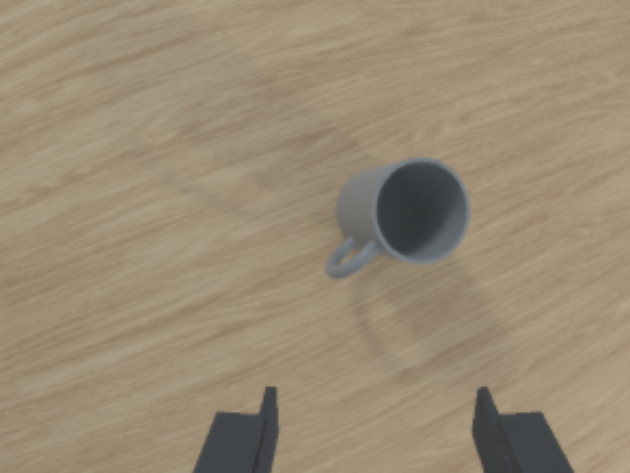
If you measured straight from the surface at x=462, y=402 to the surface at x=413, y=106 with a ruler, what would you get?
approx. 28.1cm
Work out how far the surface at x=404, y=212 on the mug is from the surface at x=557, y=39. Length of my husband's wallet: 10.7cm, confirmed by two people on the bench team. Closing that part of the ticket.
approx. 25.4cm
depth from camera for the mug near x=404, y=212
approx. 44.7cm
